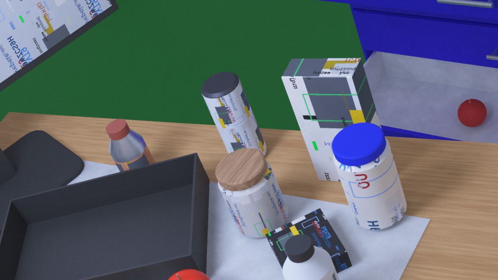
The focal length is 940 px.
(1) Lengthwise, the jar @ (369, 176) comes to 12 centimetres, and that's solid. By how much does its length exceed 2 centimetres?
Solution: 10 centimetres
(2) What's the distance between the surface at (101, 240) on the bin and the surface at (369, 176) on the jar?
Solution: approx. 36.9 centimetres
